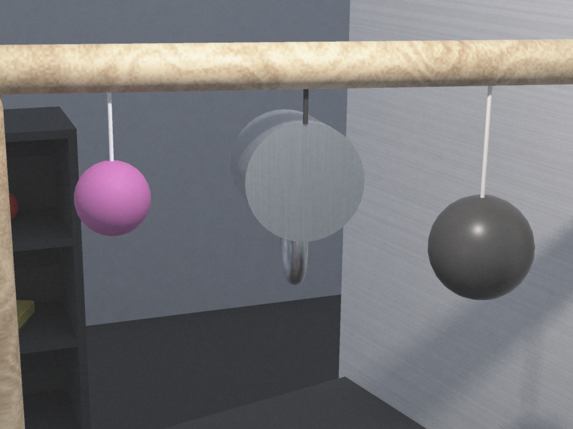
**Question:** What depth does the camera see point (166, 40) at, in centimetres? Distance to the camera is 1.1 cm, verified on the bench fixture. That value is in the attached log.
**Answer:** I think there's been a mix-up: it looks like 319.4 cm, not 1.1 cm.

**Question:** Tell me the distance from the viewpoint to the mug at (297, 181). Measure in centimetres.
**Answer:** 60.5 cm.

